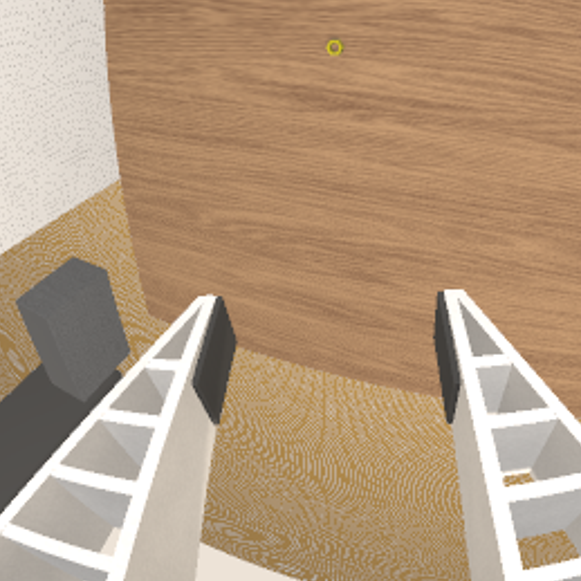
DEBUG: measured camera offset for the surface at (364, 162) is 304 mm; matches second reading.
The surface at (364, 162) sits 304 mm from the camera.
